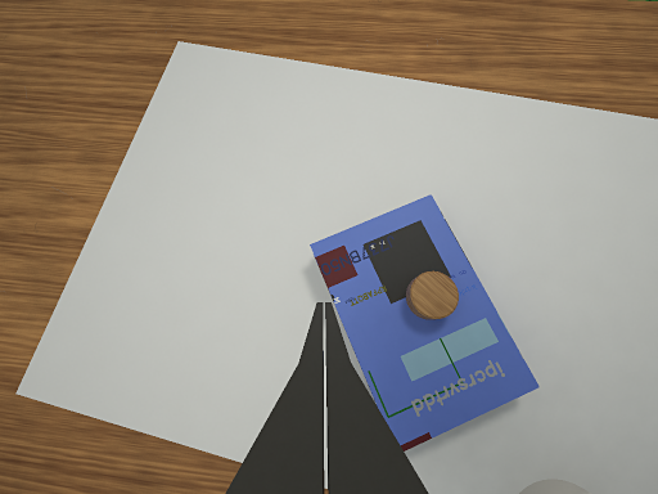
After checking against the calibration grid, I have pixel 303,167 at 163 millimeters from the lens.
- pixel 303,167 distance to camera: 163 millimeters
